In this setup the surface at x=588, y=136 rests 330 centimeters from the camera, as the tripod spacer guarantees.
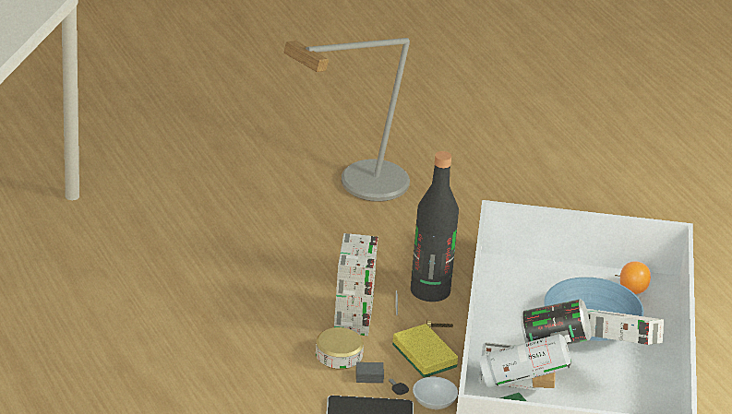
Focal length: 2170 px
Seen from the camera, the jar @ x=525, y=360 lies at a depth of 269 centimeters.
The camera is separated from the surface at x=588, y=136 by 330 centimeters.
